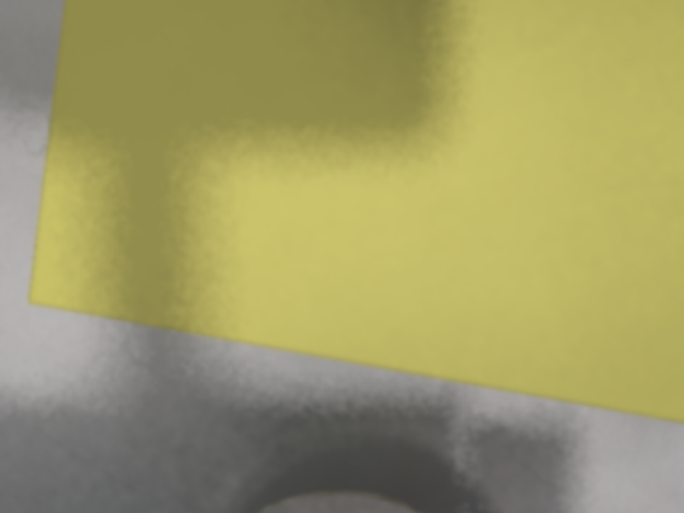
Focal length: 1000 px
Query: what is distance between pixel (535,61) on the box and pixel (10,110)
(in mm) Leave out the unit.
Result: 140
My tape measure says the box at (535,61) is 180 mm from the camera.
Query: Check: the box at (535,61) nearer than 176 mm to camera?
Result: no
